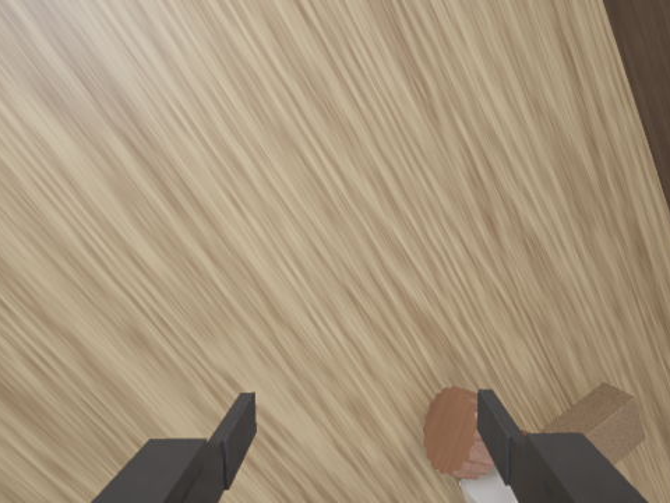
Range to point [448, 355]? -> 25.6 cm.
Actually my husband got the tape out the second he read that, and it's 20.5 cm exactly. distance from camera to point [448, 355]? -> The depth is 20.5 cm.
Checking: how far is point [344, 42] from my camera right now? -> 17.1 cm from the camera.
